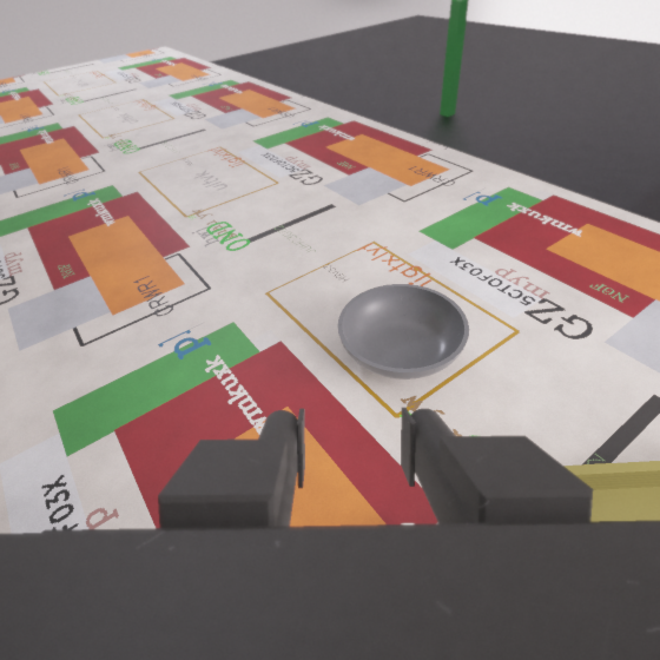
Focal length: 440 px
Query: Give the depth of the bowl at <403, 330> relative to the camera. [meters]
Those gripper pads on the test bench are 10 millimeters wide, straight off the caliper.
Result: 0.316m
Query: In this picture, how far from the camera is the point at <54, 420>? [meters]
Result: 0.283m
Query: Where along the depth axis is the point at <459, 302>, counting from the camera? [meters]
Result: 0.341m
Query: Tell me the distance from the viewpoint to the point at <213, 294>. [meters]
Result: 0.37m
